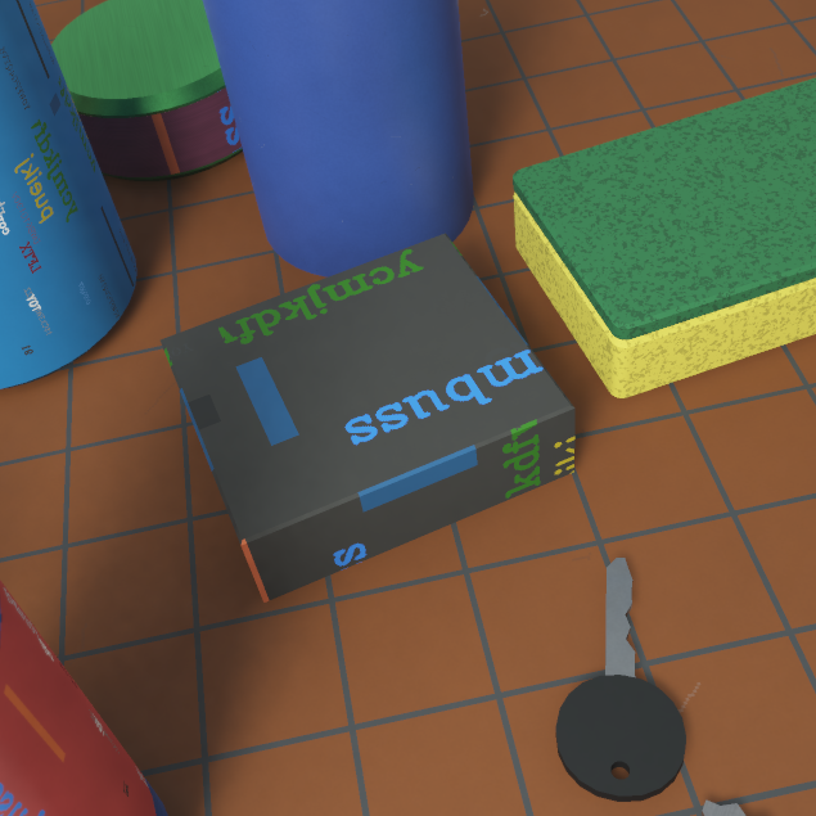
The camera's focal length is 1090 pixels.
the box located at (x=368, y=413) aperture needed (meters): 0.087
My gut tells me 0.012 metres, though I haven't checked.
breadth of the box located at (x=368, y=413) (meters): 0.087
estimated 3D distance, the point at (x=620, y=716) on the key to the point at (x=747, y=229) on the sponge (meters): 0.138
